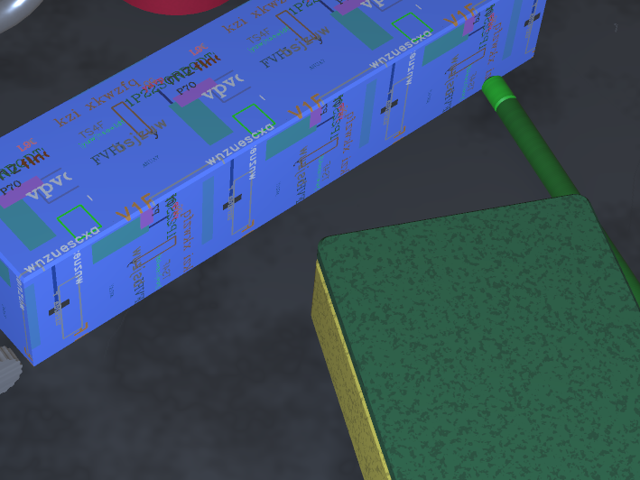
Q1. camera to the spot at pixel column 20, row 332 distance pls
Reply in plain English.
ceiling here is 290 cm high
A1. Somewhere near 43.7 cm.

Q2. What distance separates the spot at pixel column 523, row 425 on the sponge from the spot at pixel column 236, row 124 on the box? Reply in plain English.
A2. About 11.2 cm apart.

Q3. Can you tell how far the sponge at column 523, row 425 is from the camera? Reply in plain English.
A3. It's about 40.4 cm away.

